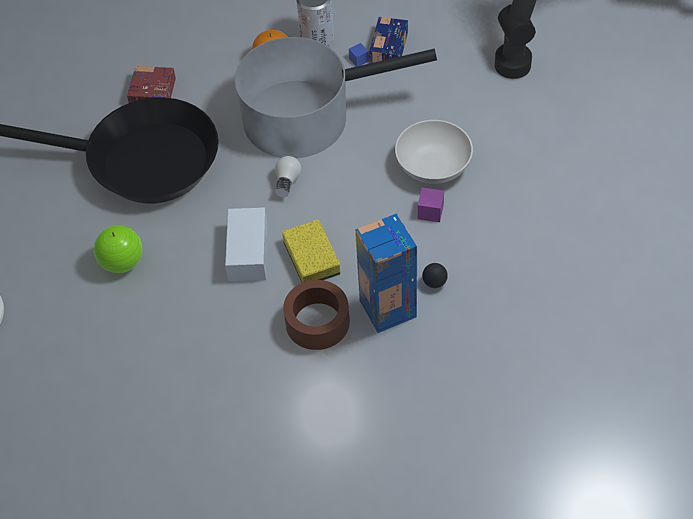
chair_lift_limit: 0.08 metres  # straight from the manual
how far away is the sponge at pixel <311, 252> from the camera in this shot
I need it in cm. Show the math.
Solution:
Physical span ≈ 7.2 cm
Opposite edges: (292, 261), (330, 244)
Span in the image = √((330 - 292)² + (261 - 244)²) = 42 px
Focal length ≈ 1250 px
Depth = focal length · physical span / span in the image = 1250 · 7.2 / 42 = 214.3 cm
